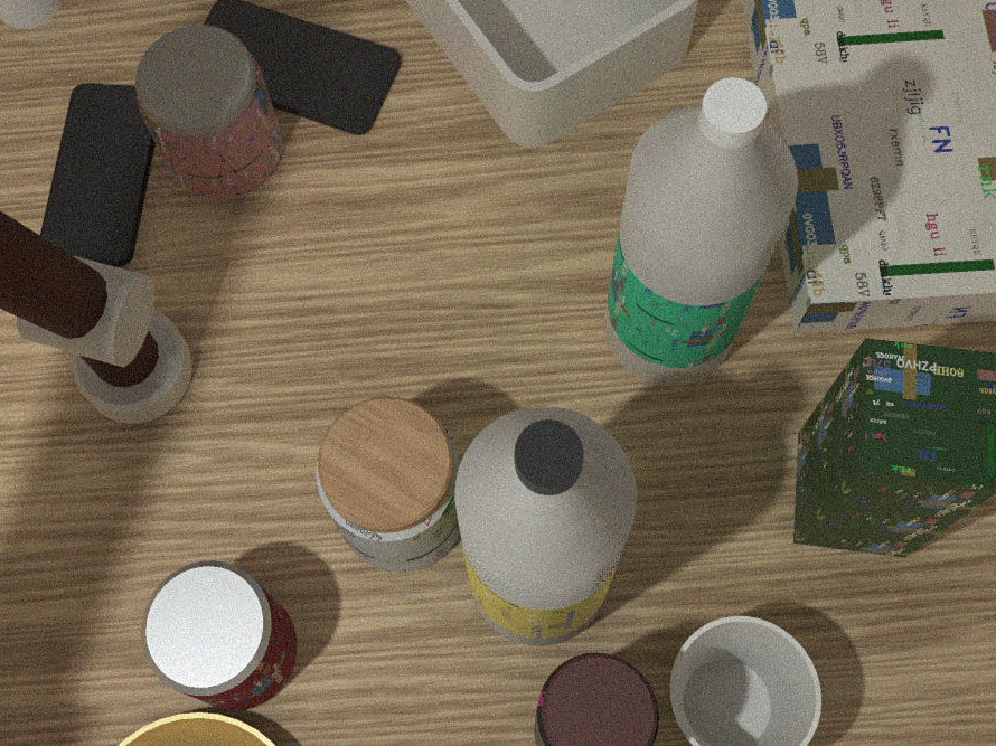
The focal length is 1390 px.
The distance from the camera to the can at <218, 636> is 78 cm.
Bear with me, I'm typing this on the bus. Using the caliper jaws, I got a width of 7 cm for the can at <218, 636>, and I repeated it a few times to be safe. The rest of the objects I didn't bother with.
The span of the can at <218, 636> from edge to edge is 7 cm.
